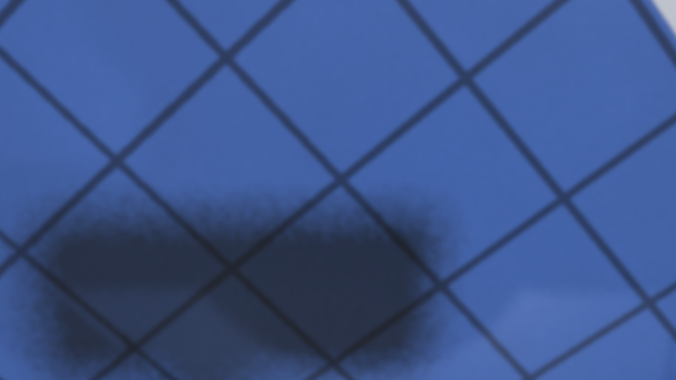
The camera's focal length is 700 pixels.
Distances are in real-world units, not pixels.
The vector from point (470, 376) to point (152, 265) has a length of 69 mm.
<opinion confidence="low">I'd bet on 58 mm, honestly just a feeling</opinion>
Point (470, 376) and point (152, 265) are 69 mm apart.
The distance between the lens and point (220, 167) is 133 mm.
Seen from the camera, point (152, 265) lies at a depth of 143 mm.
